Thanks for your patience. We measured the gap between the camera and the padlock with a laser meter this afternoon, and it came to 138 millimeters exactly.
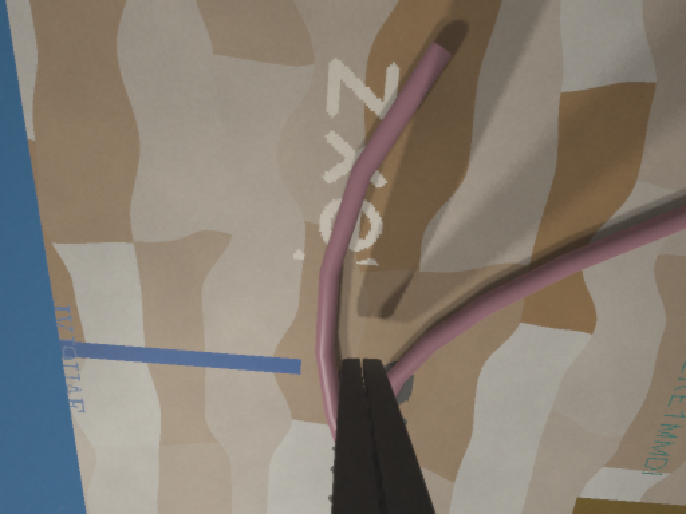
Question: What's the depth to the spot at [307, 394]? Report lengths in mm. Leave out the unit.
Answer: 163

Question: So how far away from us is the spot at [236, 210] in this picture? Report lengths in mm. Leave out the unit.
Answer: 141

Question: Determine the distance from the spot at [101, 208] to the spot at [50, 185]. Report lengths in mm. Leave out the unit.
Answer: 16

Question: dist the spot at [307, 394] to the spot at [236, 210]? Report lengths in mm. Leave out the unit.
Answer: 71

